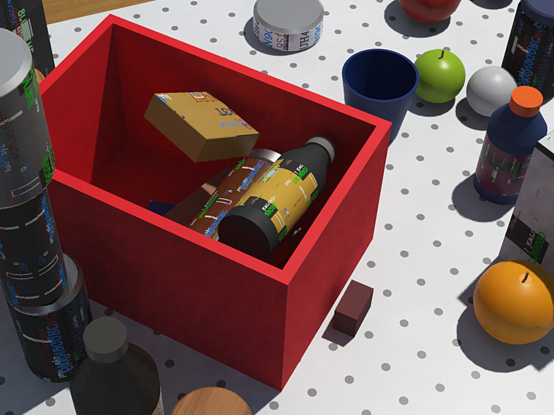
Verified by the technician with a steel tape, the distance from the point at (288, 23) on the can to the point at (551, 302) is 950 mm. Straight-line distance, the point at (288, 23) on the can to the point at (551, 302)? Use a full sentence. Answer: Measured in 3D, the distance from the point at (288, 23) on the can to the point at (551, 302) is 950 mm.
